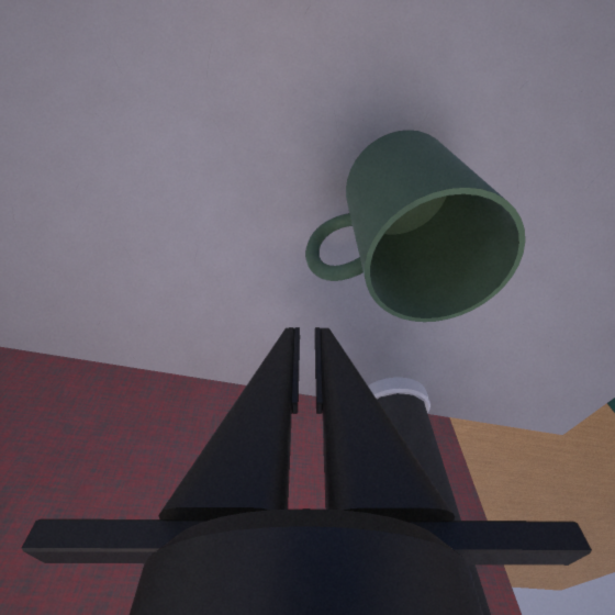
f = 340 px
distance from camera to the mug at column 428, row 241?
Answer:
27.2 cm
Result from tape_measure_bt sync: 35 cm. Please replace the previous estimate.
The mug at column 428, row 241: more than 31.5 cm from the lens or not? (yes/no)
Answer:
yes
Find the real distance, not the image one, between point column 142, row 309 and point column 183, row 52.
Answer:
29.9 cm
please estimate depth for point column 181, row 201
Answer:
36.2 cm
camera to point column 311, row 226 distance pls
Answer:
38.1 cm
